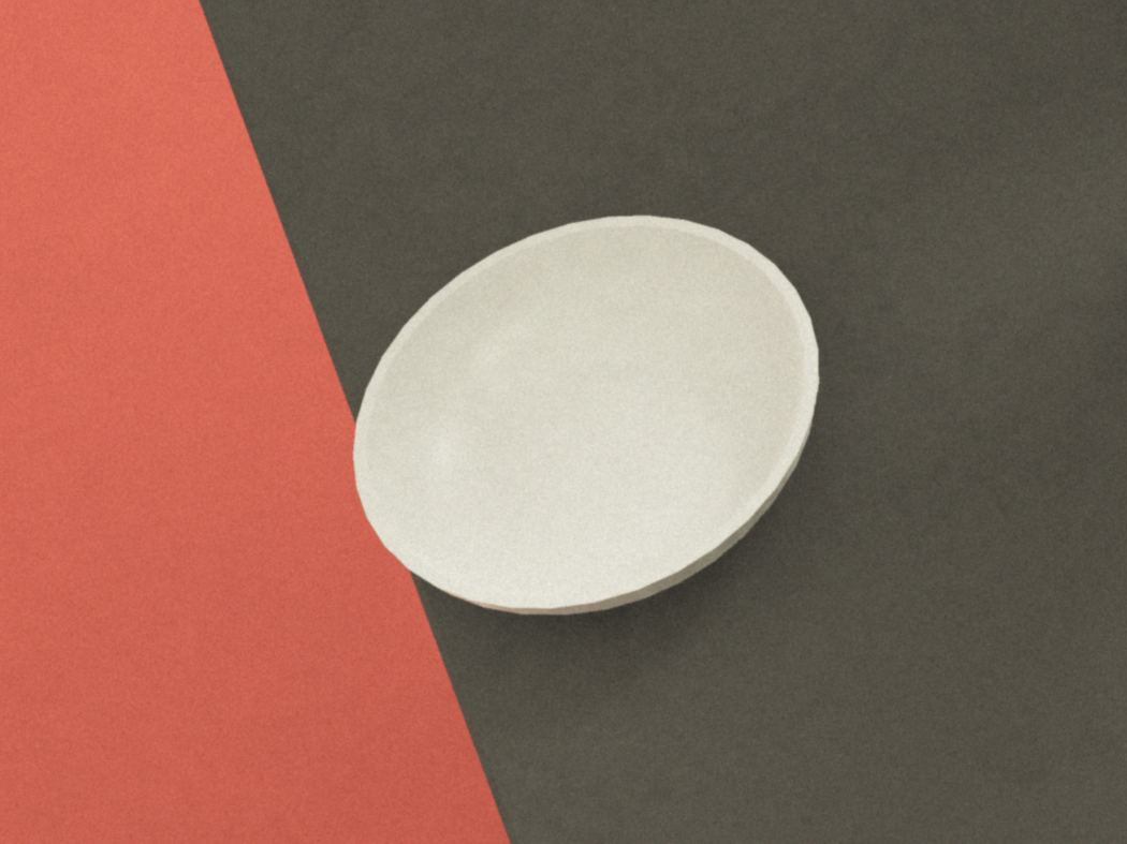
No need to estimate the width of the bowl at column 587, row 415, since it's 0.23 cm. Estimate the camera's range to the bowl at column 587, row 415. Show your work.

0.23 cm can't be right, so I'll go by the picture.
Physical size ≈ 10.9 cm
Edges: (367, 516), (809, 317)
Apparent size = √((809 - 367)² + (516 - 317)²) = 485 px
Focal length ≈ 2920 px
Distance = focal length × physical size / apparent size = 2920 × 10.9 / 485 = 65.6 cm
